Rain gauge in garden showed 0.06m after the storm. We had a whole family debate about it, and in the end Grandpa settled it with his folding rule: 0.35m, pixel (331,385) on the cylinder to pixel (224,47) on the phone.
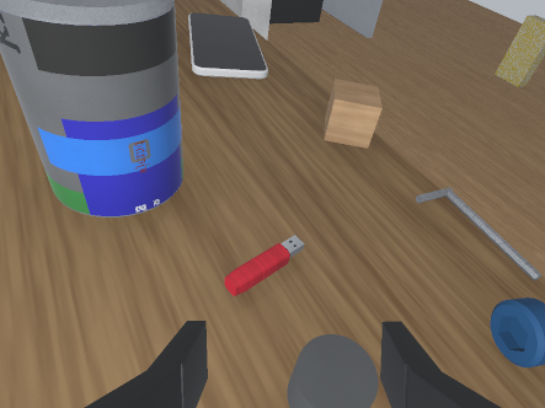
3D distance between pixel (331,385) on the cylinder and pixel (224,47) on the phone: 0.35m.
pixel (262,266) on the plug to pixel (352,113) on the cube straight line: 0.15m.
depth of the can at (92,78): 0.16m.
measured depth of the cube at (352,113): 0.28m.
